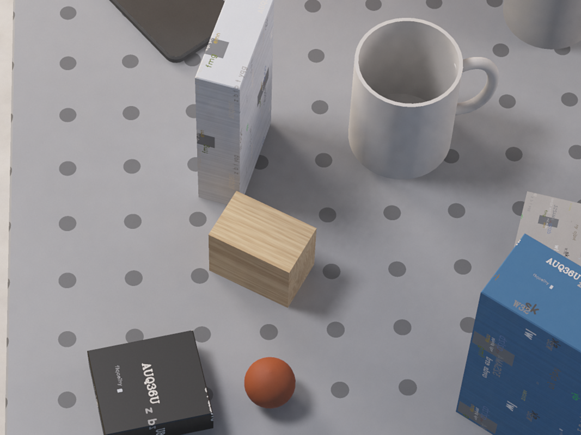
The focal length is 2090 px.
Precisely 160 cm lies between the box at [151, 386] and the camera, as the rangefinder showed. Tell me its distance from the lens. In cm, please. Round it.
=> 160
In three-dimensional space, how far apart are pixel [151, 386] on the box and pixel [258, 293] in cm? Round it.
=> 13
